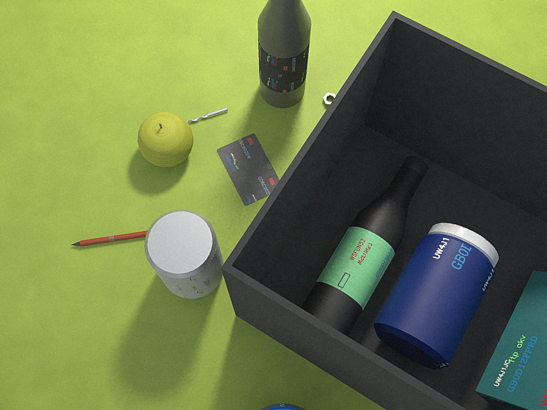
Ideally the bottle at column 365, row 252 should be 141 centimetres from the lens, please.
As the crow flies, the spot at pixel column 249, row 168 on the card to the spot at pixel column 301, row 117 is 10 centimetres.
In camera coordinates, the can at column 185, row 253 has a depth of 61.4 centimetres.
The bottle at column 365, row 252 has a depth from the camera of 66.4 centimetres.
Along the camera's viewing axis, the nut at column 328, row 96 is 79.8 centimetres out.
